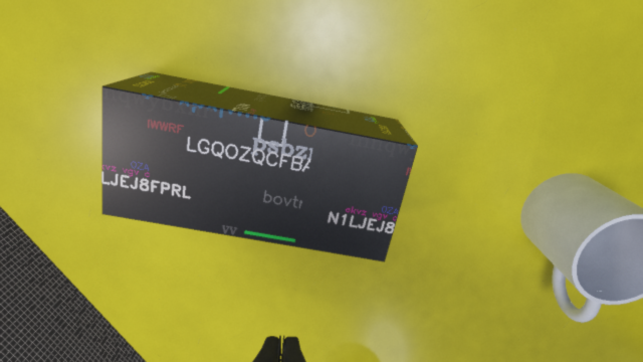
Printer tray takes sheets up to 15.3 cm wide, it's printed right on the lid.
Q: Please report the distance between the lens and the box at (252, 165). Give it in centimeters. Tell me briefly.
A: It's 26.1 cm away.
